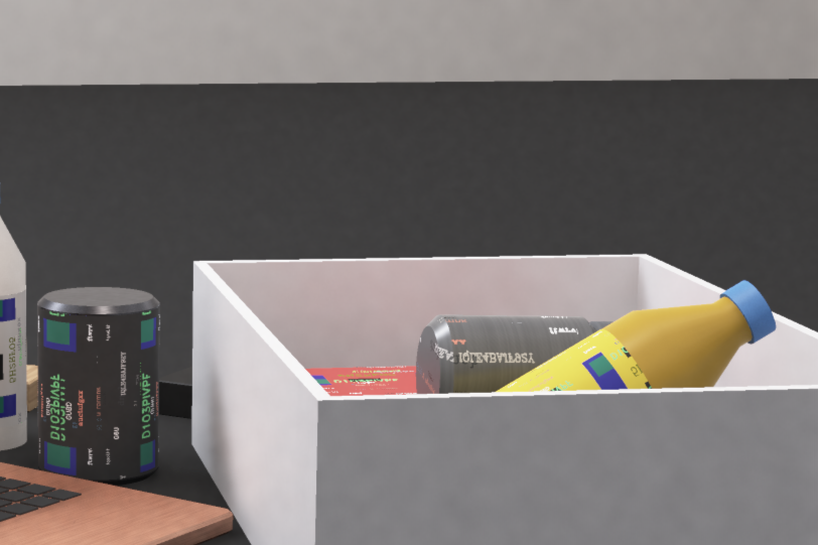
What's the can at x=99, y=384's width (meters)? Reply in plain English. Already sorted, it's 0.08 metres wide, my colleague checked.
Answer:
0.08 metres wide.
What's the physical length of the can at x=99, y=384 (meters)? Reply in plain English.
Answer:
It's 0.13 metres long.
